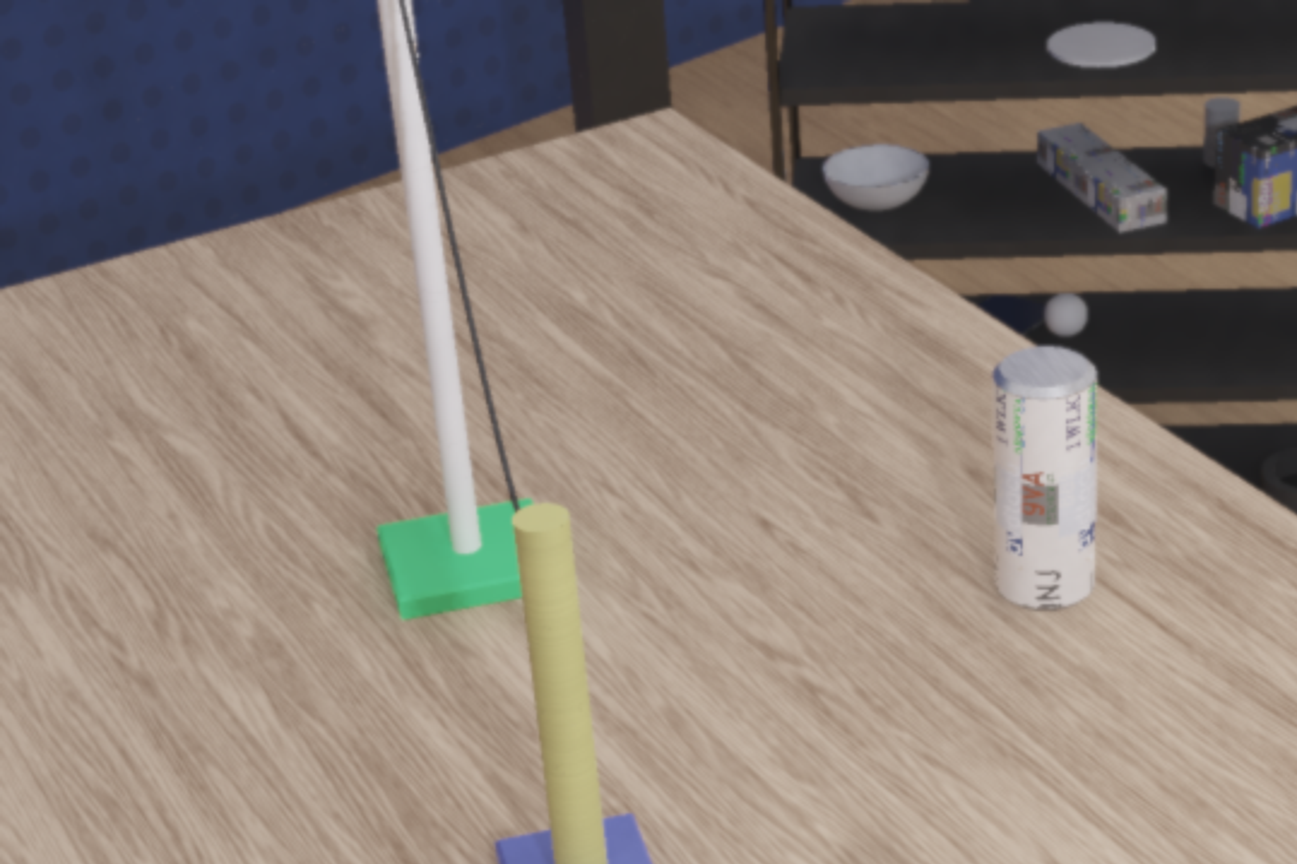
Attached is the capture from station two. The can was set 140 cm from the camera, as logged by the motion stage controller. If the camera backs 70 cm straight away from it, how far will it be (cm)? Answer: That comes to 210 cm.
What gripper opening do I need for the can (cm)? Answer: In reality, the can is 5 cm wide.
